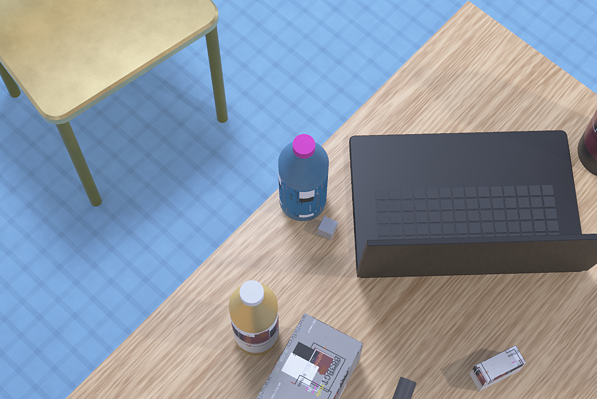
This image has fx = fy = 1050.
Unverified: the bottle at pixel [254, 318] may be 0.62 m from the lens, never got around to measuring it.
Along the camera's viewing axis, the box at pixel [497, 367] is 1.4 m out.
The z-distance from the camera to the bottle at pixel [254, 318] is 1.33 m.
